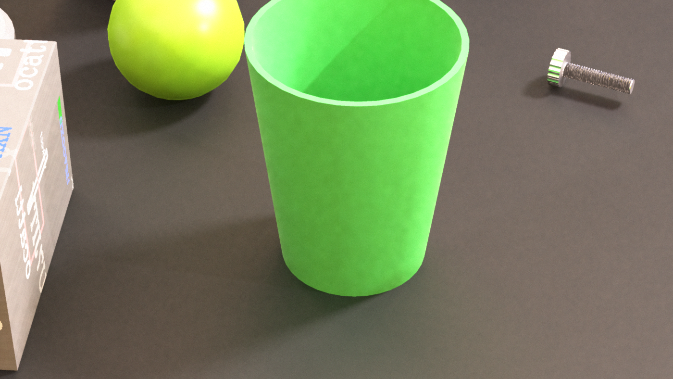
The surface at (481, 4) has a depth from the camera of 92.4 centimeters.
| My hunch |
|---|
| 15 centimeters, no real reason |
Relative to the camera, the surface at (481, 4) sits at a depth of 92.4 centimeters.
